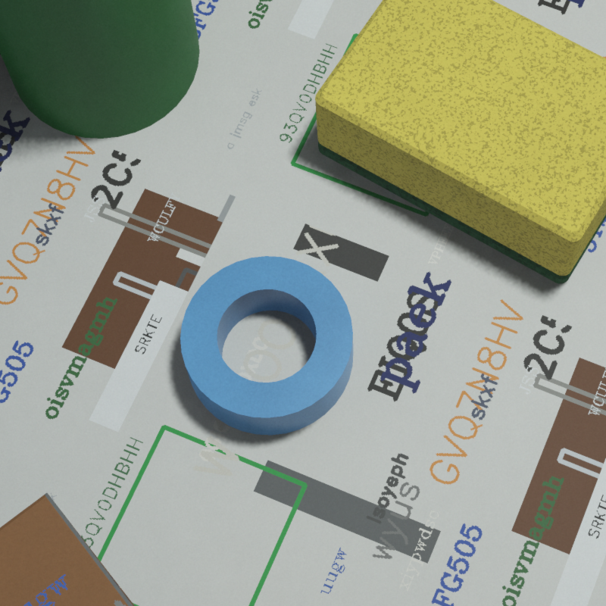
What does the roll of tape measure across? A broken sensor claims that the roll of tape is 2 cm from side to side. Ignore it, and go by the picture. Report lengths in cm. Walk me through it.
Depth ≈ 49.1 cm
Opposite edges: (181, 348), (352, 342)
Apparent span = √((352 − 181)² + (348 − 342)²) = 171 px
Focal length ≈ 1530 px
Real span = depth × apparent span ÷ focal length = 49.1 × 171 ÷ 1530 = 5.5 cm
